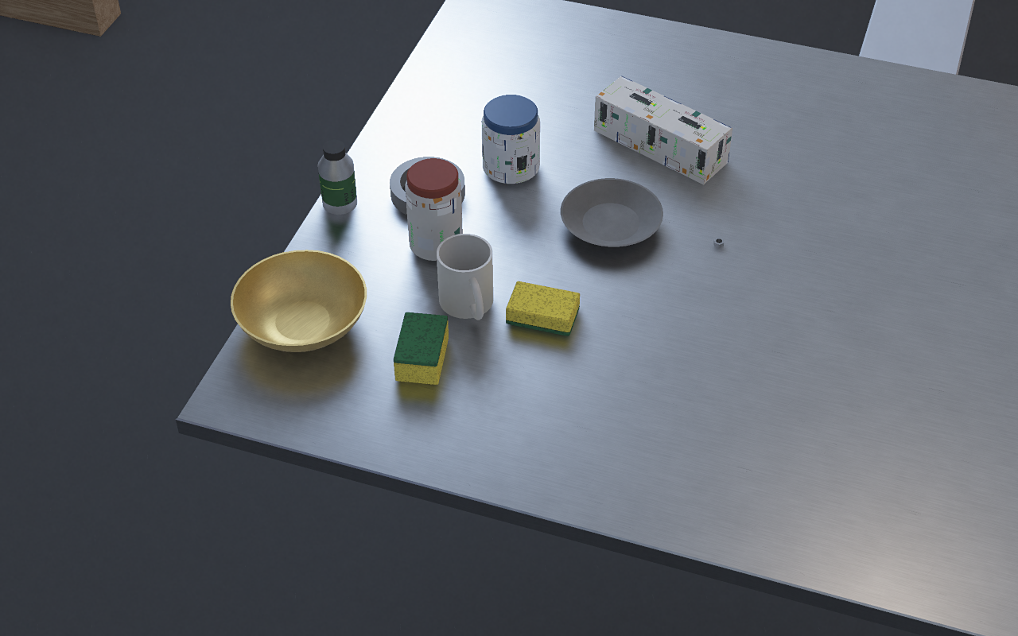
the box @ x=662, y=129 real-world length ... 0.21 metres
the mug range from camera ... 1.96 metres
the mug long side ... 0.11 metres
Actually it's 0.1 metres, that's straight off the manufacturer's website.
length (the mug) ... 0.1 metres
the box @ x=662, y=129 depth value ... 1.99 metres
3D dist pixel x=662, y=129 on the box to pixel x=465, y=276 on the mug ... 0.38 metres
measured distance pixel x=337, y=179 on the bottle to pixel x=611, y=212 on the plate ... 0.35 metres
